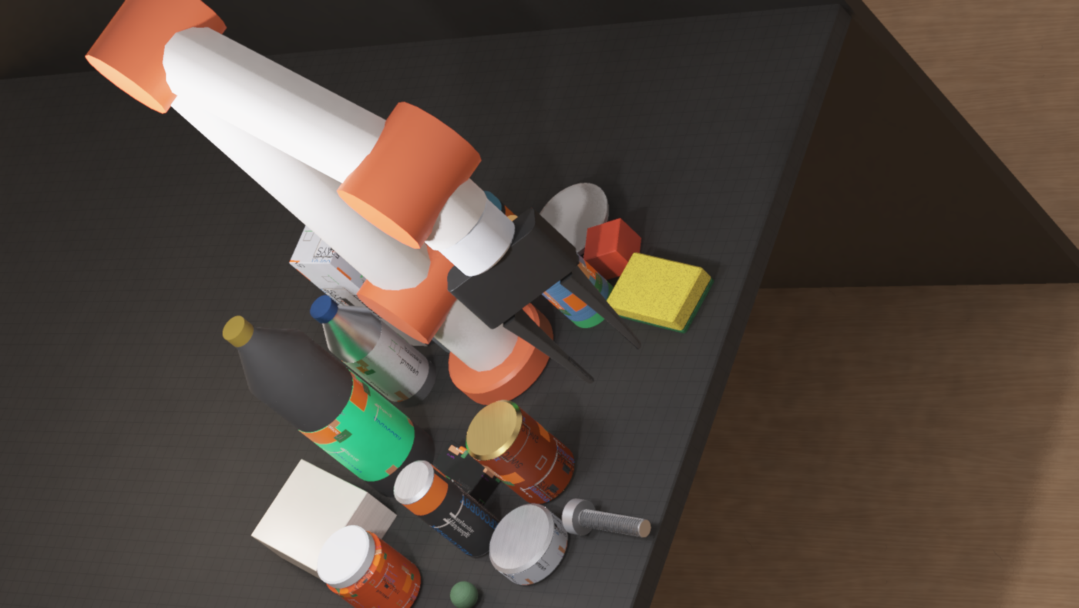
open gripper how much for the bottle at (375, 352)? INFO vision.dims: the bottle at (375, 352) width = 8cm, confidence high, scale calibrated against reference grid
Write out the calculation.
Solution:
Physical size ≈ 8.0 cm (your figure)
So the width is 8.0 cm.
